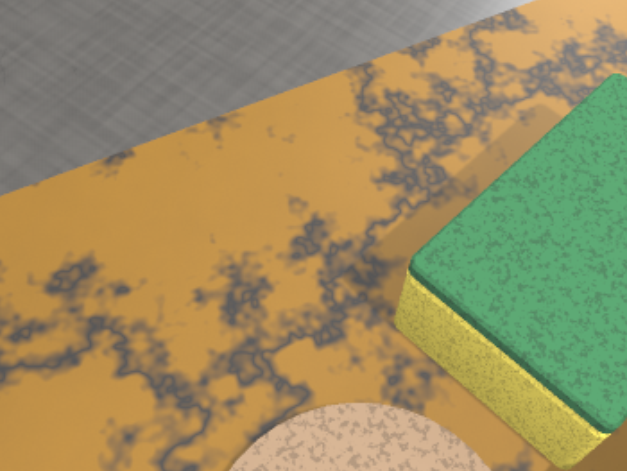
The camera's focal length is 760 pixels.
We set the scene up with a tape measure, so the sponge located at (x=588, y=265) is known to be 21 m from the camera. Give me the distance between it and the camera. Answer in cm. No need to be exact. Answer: 21 m can't be right. It looks like about 21 cm.
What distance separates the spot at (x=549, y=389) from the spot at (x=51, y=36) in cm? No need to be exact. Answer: 23 cm
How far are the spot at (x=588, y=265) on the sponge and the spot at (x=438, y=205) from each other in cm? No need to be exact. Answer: 7 cm
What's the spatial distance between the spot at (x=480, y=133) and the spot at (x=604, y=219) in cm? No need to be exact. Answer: 8 cm
